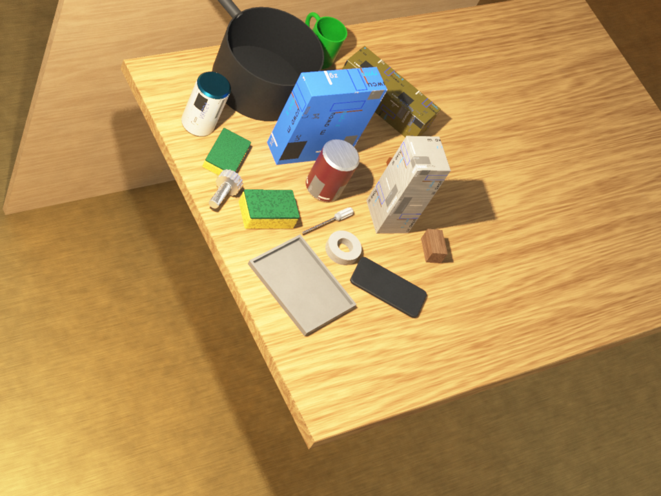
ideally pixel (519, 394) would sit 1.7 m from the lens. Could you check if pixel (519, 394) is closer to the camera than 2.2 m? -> No
